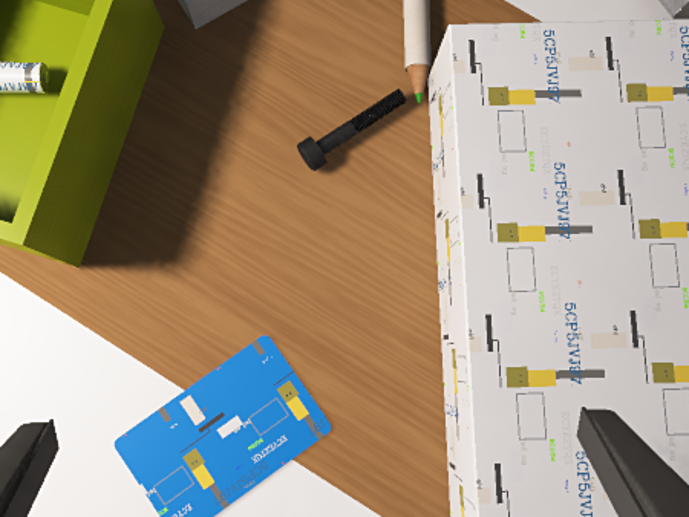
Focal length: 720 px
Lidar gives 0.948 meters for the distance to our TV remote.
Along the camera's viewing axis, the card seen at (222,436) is 0.328 meters out.
